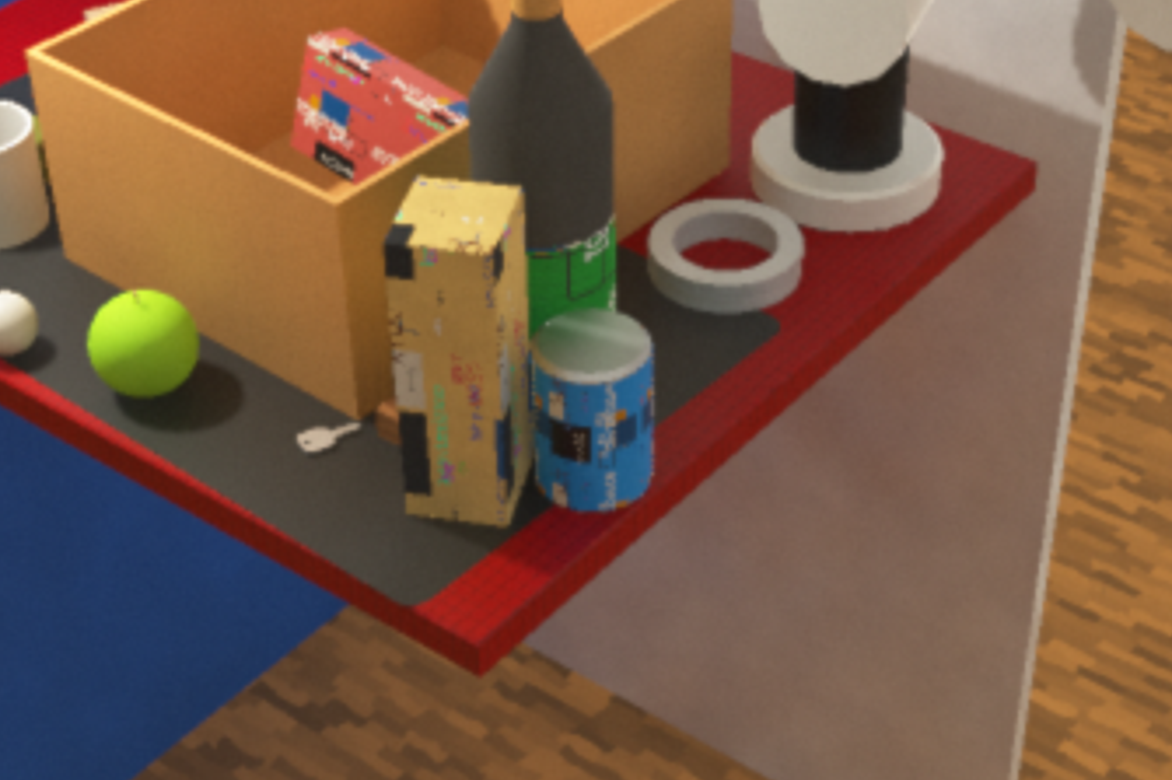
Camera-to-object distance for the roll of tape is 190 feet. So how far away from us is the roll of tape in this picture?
I think there's been a mix-up: it looks like 5.2 feet, not 190 feet.

